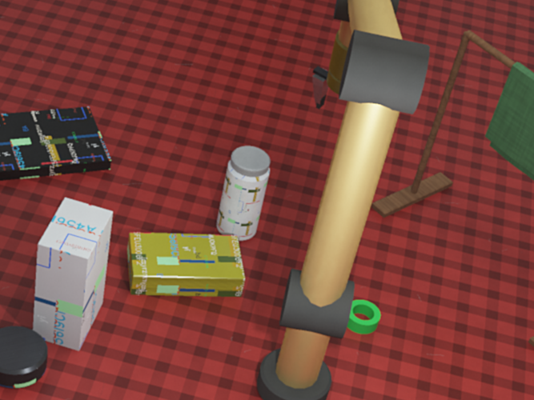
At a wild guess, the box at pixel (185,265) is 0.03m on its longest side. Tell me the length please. Looks like 0.16m.
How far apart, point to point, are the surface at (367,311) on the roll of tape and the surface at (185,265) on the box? Close to 0.27m.
